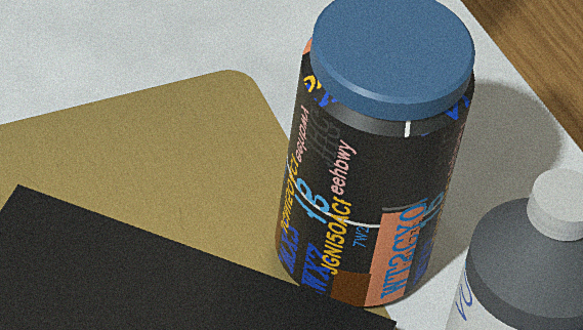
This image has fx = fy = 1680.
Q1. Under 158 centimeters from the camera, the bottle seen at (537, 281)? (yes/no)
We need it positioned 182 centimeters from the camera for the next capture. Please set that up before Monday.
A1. yes

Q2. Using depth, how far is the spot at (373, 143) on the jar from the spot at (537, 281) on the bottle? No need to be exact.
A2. 9 centimeters

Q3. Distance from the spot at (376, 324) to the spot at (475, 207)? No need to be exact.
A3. 13 centimeters

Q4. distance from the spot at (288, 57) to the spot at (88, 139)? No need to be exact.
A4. 13 centimeters

